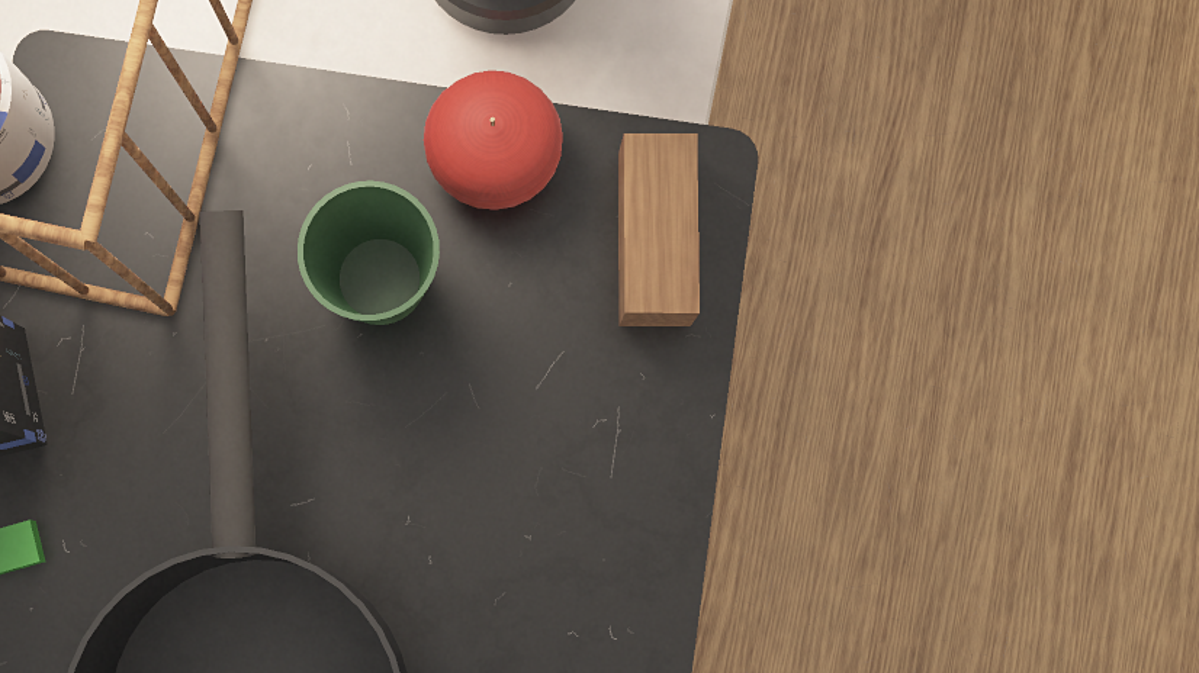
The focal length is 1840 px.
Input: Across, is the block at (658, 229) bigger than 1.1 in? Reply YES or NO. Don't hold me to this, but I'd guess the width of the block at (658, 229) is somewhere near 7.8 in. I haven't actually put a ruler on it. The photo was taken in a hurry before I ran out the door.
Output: YES
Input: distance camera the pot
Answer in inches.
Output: 39 in
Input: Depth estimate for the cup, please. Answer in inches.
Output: 40.4 in
